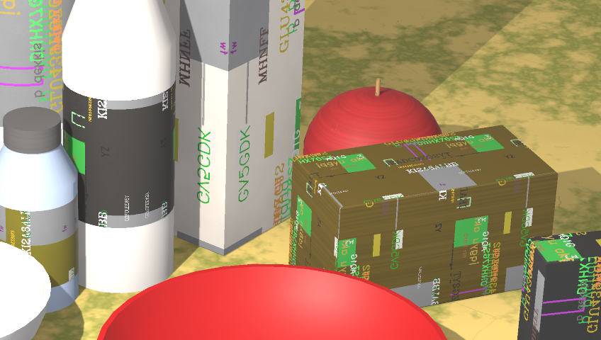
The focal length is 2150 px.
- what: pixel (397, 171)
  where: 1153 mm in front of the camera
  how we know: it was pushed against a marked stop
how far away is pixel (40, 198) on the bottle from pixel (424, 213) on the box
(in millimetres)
201 mm
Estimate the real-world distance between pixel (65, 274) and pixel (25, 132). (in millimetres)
85 mm
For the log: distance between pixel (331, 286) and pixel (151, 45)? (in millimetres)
156 mm
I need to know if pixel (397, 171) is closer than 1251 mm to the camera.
yes
